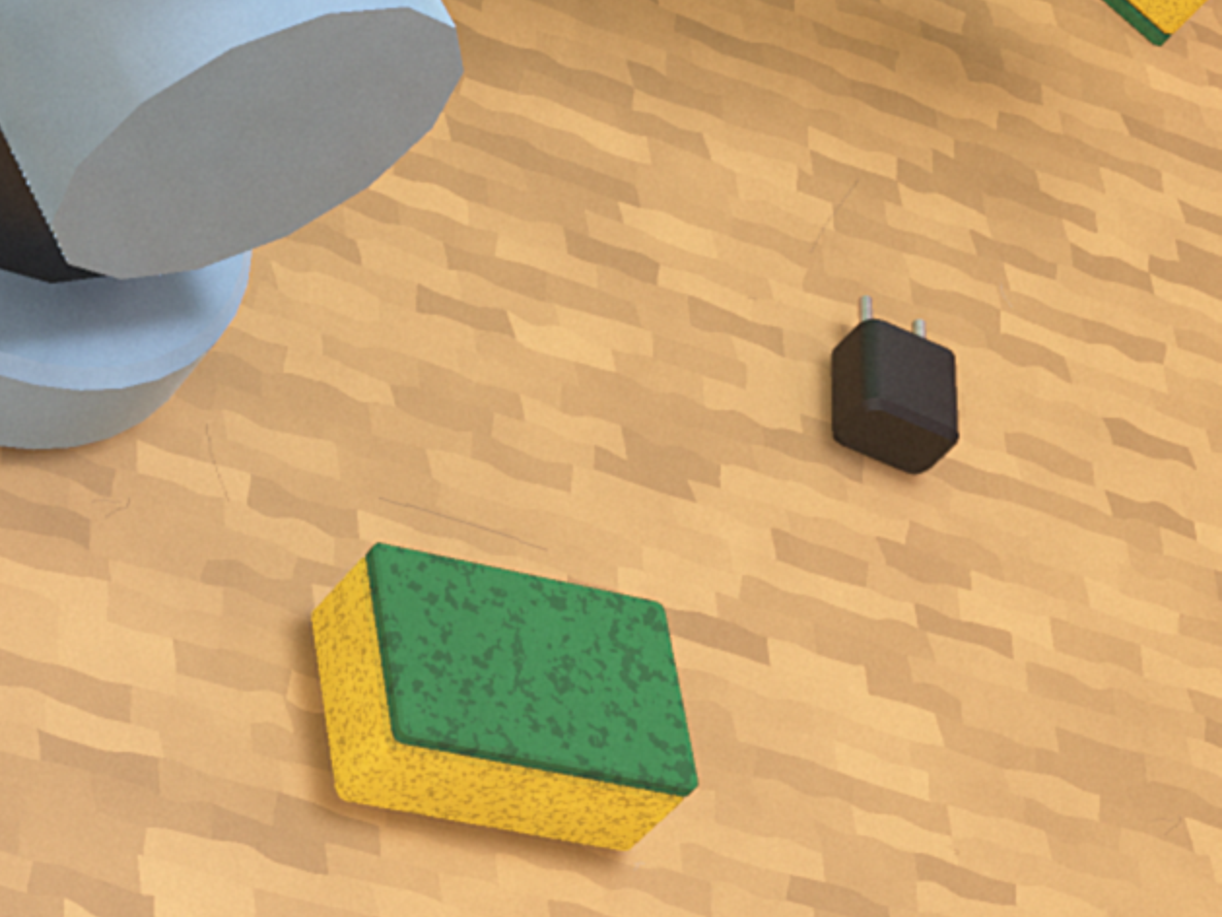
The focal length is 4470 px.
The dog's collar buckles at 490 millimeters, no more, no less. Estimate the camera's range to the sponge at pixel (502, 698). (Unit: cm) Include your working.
Physical size ≈ 9.7 cm
Endpoints: (318, 663), (689, 730)
Size in the image = √((689 - 318)² + (730 - 663)²) = 377 px
Distance = focal length · physical size / size in the image = 4470 · 9.7 / 377 = 115.0 cm
